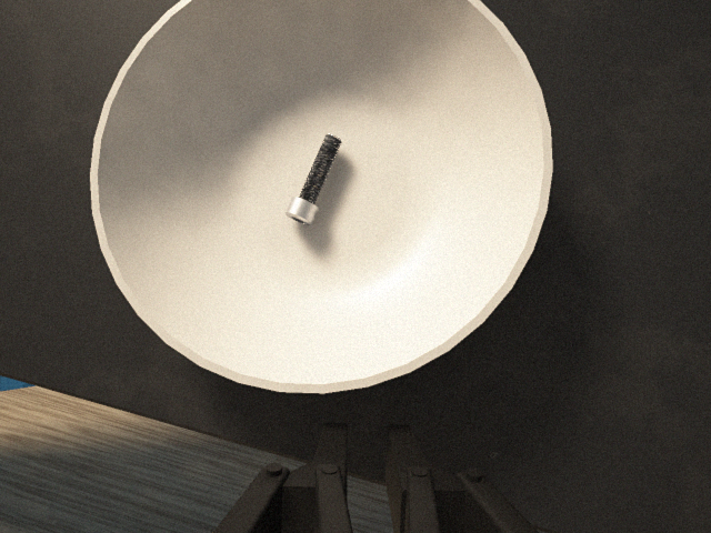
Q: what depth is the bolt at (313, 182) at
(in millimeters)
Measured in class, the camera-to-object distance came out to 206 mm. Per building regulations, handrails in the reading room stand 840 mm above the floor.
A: 206
